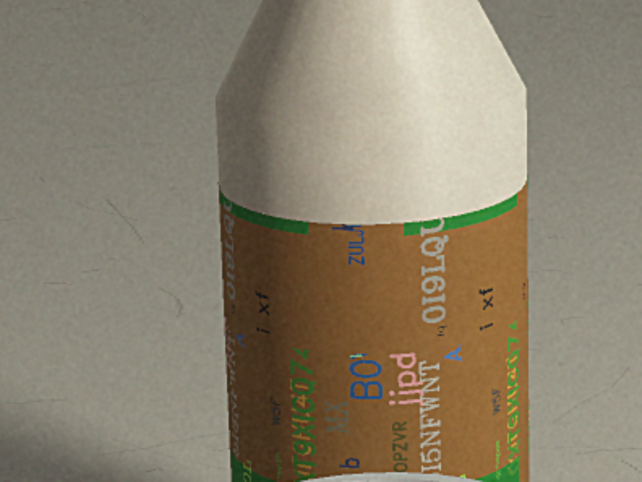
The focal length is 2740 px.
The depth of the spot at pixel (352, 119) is 53.9 cm.
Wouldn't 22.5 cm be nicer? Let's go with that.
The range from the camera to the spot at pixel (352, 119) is 53.9 cm.
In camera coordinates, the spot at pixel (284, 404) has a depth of 56.3 cm.
